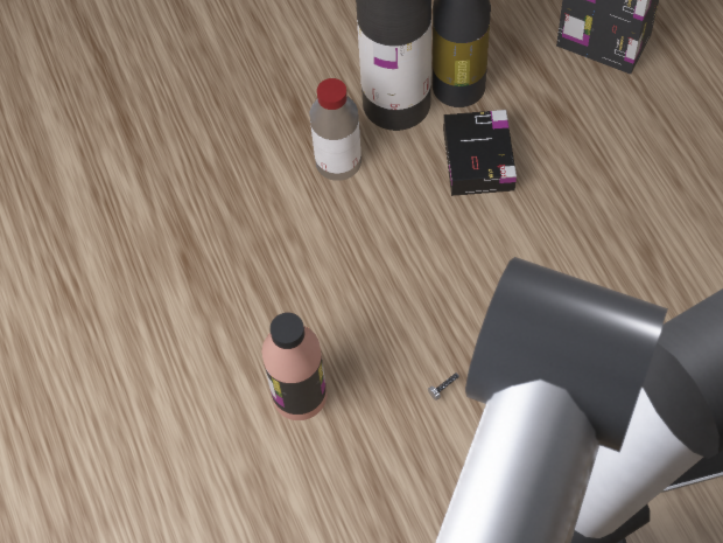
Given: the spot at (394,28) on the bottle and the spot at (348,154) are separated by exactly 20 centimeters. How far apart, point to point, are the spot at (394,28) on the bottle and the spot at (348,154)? 20 centimeters
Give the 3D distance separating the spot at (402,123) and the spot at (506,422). 118.8 centimeters
